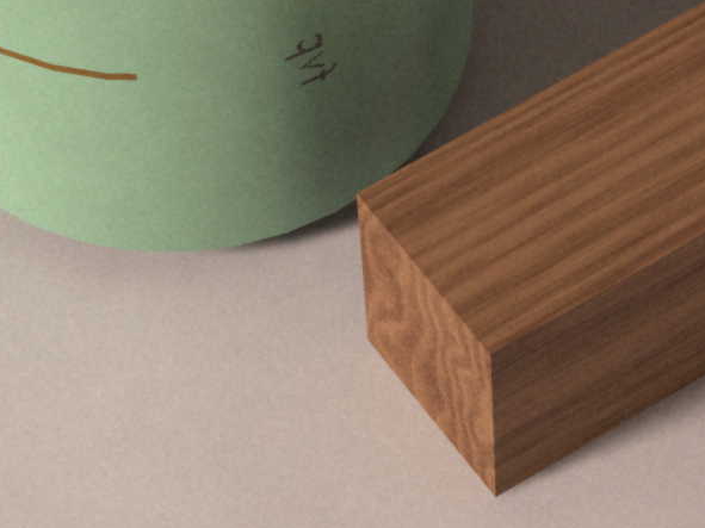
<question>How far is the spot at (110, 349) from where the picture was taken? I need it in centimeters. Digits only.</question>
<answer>61.8</answer>
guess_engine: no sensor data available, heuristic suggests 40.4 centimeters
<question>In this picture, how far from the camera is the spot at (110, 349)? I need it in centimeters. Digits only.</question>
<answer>61.8</answer>
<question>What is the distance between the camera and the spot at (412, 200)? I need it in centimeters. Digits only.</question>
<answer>58.6</answer>
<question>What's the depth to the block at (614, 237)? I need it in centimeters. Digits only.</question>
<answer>58.1</answer>
